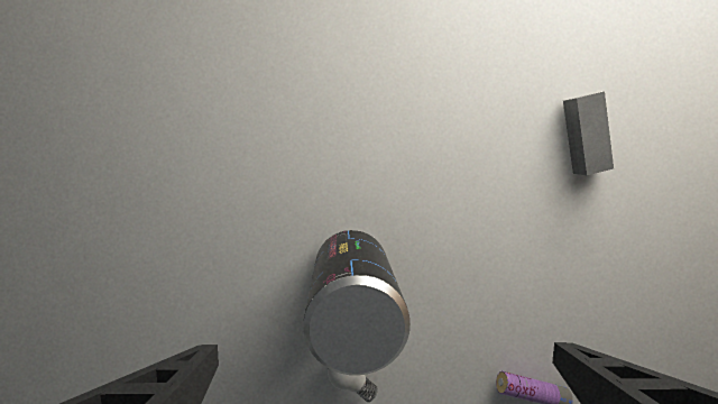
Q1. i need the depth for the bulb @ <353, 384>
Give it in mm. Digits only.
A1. 329

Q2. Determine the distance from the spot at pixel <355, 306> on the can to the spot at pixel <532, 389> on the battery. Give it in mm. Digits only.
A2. 245

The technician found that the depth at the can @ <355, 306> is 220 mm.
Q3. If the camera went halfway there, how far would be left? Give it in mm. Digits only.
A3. 110

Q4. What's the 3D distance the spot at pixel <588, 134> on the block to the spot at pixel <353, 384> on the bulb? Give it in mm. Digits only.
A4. 305

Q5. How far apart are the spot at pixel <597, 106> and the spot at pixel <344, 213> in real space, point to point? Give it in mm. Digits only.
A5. 238

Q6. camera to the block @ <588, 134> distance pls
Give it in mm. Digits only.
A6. 316

